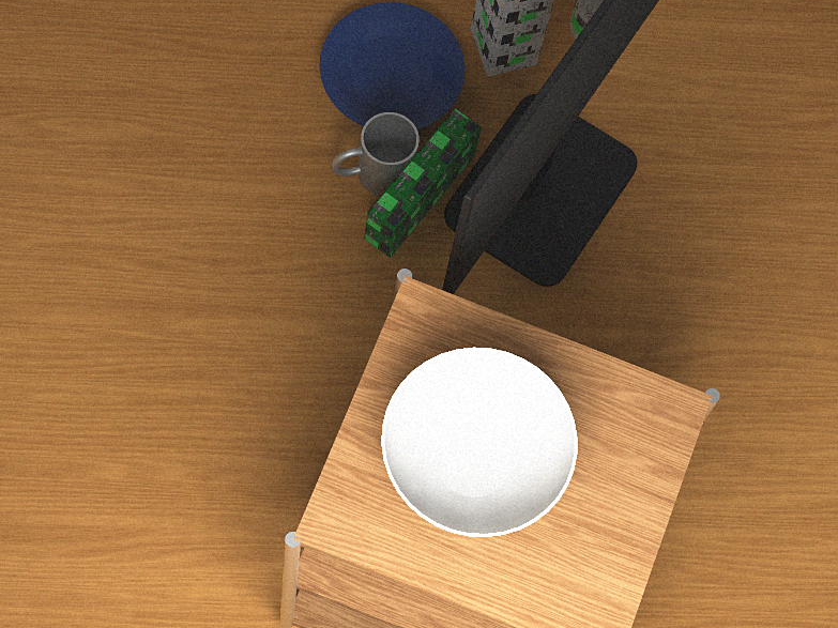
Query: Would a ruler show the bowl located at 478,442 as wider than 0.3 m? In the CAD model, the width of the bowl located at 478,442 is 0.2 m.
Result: No
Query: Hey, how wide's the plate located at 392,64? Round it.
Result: About 0.2 m
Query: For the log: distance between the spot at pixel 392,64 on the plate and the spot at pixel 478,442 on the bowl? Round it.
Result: About 0.8 m
